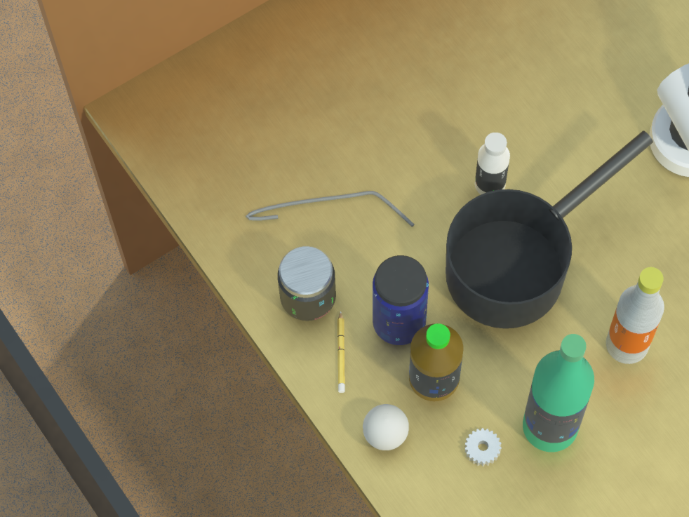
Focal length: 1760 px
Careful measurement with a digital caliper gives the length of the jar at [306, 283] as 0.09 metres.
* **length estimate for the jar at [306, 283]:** 0.09 metres.
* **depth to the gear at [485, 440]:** 1.99 metres.
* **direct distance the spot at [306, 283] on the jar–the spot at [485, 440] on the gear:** 0.27 metres.
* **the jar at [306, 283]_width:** 0.06 metres.
